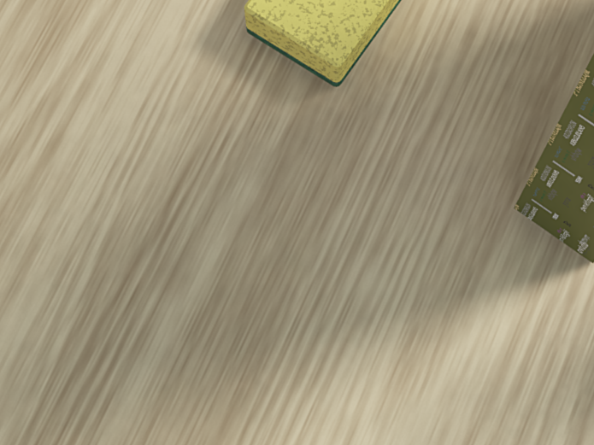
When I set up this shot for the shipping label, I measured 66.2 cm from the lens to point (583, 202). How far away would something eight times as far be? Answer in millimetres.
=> 5296 millimetres
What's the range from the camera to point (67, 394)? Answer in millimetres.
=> 708 millimetres
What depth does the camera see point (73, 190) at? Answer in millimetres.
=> 742 millimetres
